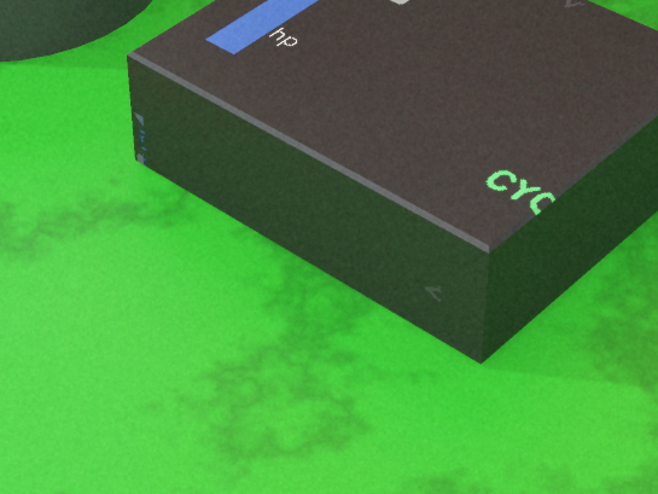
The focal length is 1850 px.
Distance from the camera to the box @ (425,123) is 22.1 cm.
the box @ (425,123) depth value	22.1 cm
